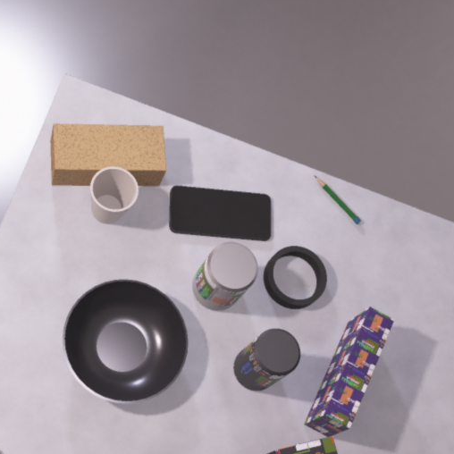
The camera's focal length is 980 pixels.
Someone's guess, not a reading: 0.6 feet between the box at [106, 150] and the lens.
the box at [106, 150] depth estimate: 4.7 feet
